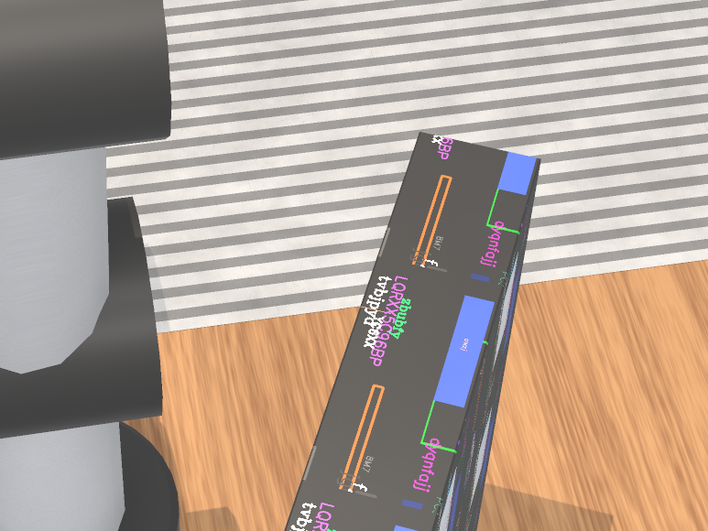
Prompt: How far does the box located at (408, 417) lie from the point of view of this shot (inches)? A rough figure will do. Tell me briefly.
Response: Somewhere near 32 inches.

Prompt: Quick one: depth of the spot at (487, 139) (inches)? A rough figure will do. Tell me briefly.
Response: Its depth is about 90 inches.

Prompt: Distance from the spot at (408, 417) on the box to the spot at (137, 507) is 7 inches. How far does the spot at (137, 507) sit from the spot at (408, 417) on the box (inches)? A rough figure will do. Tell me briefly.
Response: I get 7 inches.

